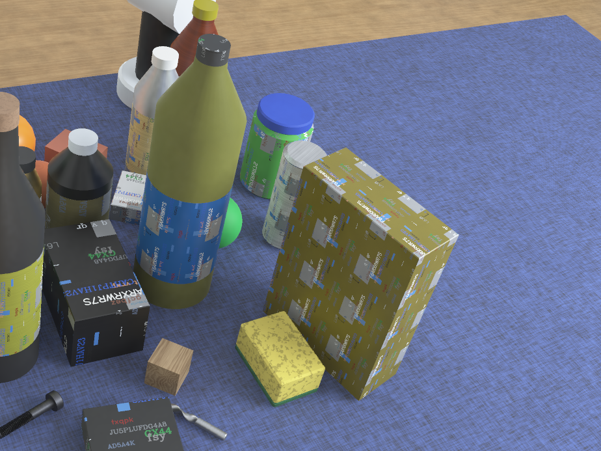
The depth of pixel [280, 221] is 105.2 cm.
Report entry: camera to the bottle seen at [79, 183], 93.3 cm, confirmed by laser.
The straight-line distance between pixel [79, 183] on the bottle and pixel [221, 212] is 15.7 cm.
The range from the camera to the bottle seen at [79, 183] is 93.3 cm.
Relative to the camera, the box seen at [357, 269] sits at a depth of 86.3 cm.
